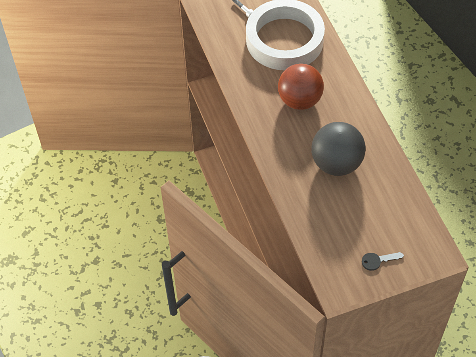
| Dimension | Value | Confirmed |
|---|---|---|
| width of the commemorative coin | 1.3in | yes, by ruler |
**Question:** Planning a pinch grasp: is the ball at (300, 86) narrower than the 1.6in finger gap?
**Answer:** No.

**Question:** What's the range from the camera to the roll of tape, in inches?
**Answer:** About 51.6in.

